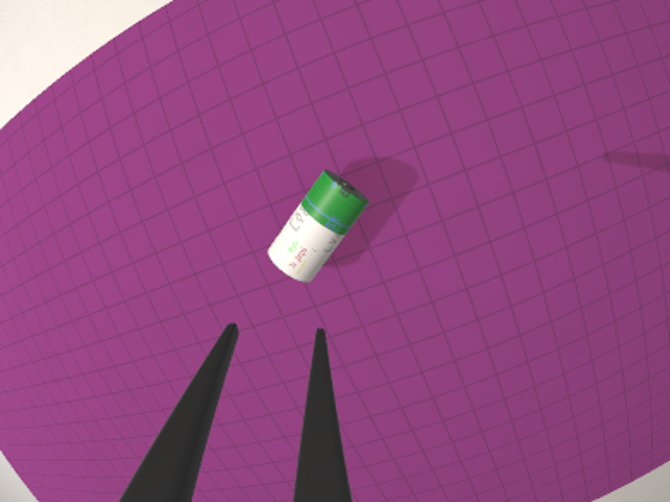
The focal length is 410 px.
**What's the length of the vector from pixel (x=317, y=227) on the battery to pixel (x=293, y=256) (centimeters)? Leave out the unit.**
2.3

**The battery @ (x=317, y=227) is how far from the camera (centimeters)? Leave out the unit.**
23

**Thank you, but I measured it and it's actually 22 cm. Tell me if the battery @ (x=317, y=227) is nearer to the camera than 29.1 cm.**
yes

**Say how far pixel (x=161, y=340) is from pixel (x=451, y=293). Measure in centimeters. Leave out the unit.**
21.3

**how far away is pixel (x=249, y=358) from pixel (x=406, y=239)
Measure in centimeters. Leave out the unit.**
14

